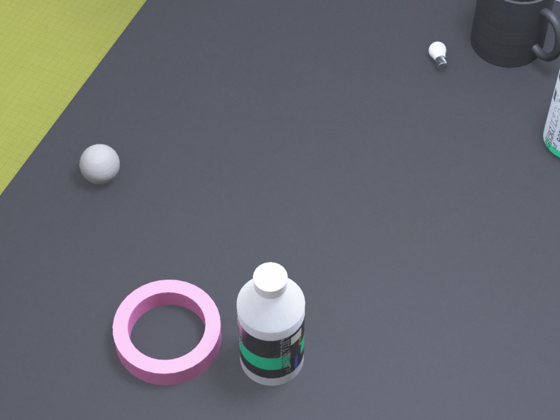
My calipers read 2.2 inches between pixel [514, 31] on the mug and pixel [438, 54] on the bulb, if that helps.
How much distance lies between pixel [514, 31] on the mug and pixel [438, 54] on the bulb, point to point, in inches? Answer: 2.2
